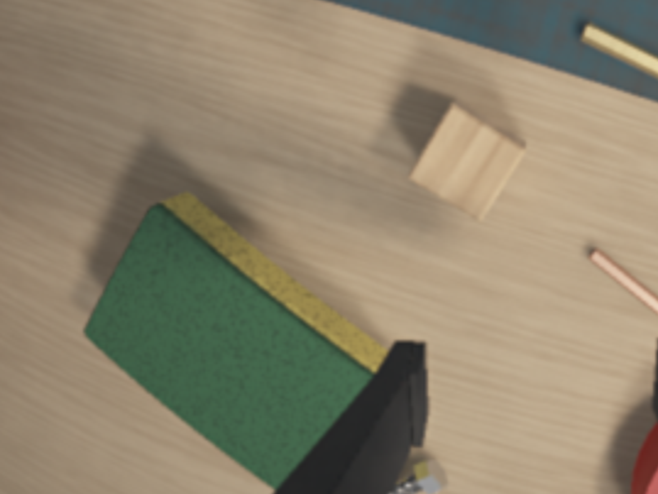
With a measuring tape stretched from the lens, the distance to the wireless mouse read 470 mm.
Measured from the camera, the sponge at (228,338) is 231 mm away.
